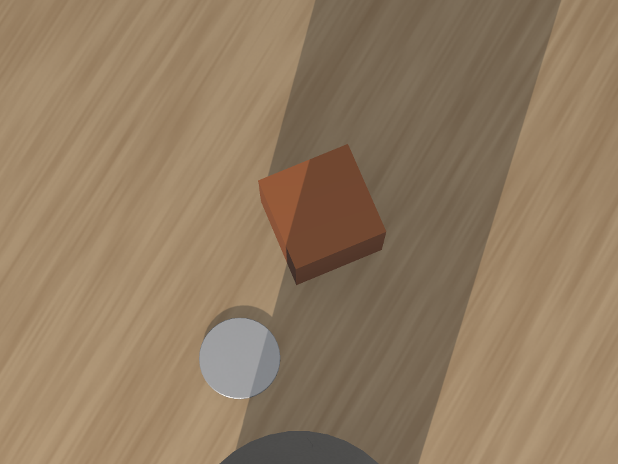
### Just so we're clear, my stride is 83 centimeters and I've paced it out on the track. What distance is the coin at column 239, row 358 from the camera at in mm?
about 485 mm

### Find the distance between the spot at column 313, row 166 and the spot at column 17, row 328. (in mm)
about 108 mm

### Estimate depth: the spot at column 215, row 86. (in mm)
about 505 mm

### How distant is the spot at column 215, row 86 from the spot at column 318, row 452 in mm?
about 179 mm

